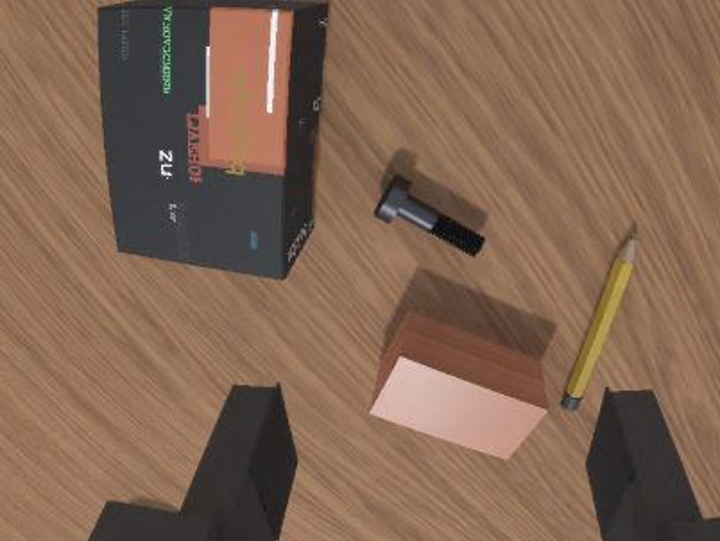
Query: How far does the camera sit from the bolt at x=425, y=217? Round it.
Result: roughly 21 cm
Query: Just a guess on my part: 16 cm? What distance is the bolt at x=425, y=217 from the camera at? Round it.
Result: roughly 21 cm
